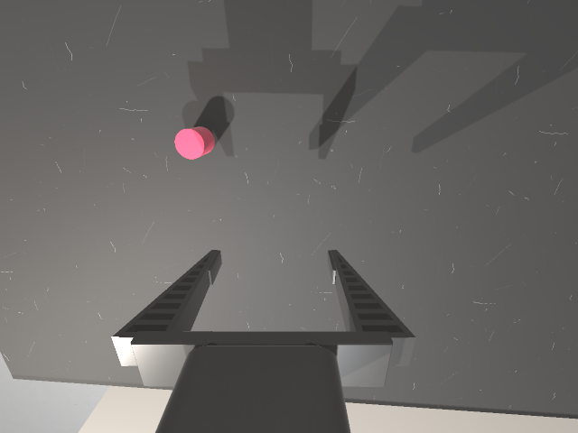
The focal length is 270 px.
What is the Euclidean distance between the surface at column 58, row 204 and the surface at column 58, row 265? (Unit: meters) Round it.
0.07
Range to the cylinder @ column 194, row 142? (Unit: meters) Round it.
0.19
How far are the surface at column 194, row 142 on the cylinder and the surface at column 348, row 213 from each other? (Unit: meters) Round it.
0.14
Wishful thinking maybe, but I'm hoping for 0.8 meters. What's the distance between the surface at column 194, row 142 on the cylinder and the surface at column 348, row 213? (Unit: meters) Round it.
0.14
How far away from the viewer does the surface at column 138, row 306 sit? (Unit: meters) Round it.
0.28
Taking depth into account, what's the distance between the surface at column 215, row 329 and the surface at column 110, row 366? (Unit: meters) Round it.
0.15
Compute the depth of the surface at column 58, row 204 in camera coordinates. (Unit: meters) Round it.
0.24
